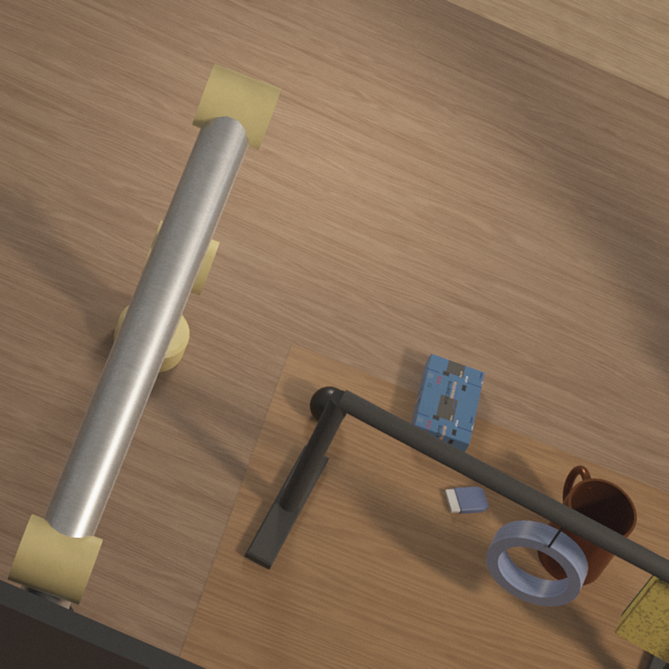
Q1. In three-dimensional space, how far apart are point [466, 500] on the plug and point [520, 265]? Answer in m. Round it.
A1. Just about 0.4m.

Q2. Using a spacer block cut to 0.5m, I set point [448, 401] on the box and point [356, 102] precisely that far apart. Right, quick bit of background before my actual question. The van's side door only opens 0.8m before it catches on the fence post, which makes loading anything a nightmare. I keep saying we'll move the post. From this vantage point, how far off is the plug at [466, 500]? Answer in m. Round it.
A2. 2.6m from the camera.

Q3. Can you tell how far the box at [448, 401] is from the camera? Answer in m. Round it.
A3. The depth is 2.7m.

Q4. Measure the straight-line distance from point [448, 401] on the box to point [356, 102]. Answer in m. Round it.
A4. It comes to 0.5m.

